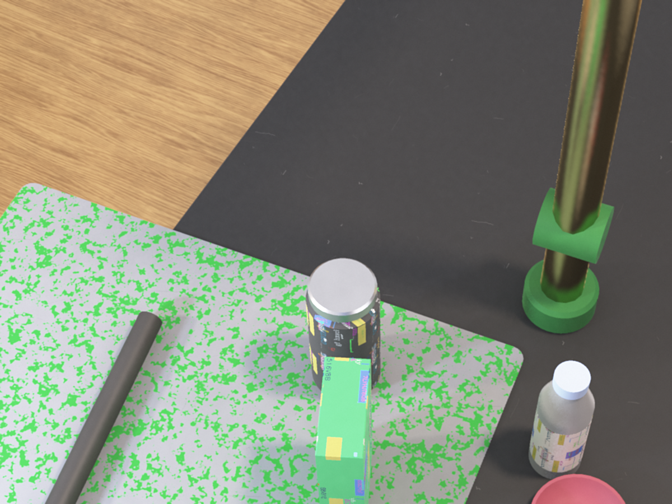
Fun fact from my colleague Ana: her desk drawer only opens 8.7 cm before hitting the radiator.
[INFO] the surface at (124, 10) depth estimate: 275 cm.
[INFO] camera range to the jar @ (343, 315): 119 cm.
